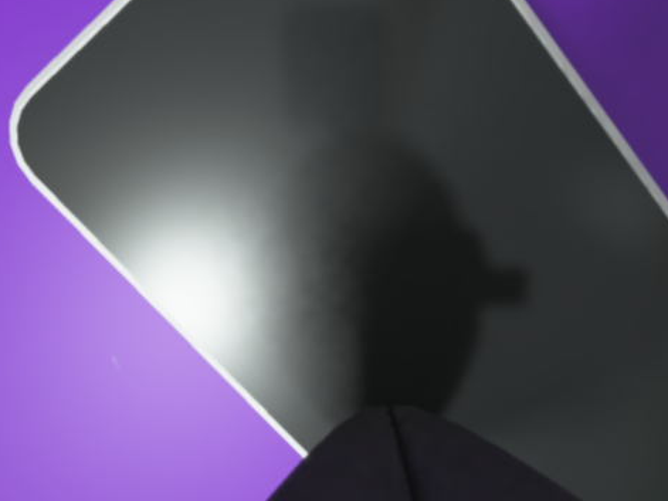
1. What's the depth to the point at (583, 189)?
8.9cm.
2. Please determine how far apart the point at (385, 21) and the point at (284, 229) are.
3.5cm.
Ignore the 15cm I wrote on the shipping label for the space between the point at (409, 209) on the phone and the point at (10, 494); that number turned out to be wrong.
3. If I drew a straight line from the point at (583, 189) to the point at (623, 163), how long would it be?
0.7cm.
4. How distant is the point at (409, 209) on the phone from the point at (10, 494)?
9.9cm.
